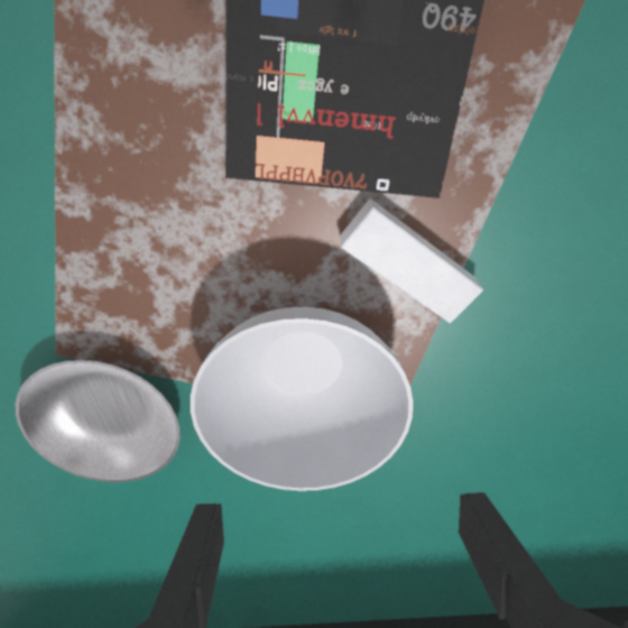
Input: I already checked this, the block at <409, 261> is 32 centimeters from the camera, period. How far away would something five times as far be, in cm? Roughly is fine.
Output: 160
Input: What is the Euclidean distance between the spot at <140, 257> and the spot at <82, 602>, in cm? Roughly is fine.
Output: 46
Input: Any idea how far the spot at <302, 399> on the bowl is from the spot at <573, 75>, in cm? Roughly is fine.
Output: 29
